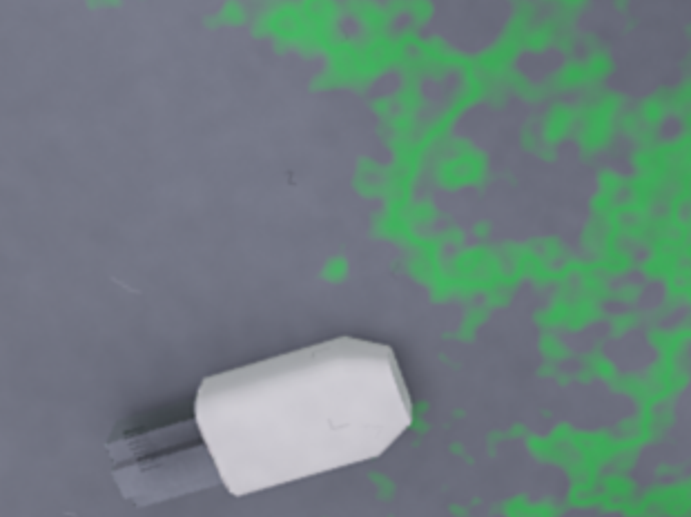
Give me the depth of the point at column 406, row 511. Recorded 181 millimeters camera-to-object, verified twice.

181 millimeters

